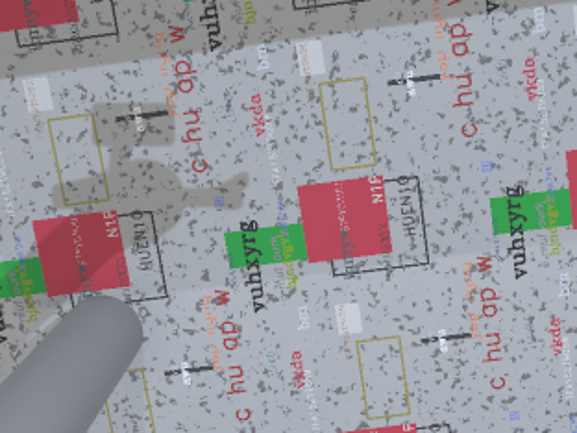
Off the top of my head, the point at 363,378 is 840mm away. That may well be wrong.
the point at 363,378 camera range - 1018mm
